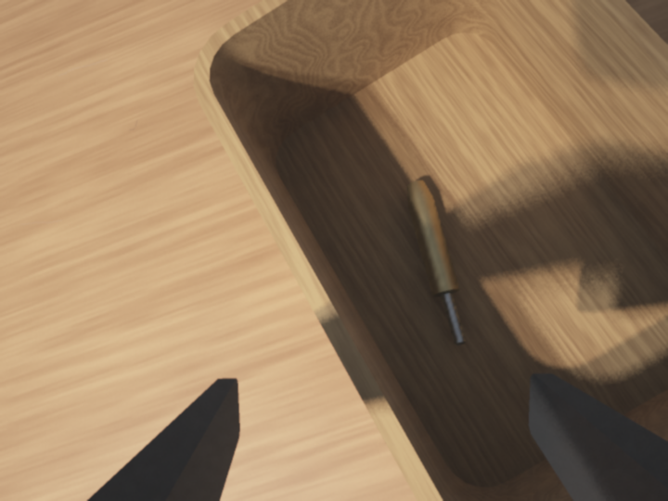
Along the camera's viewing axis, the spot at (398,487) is 18.3 cm out.
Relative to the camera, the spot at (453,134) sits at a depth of 20.6 cm.
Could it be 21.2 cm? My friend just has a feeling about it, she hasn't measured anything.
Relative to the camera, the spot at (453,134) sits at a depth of 20.6 cm.
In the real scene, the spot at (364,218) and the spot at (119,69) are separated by 13.8 cm, point to point.
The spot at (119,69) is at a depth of 25 cm.
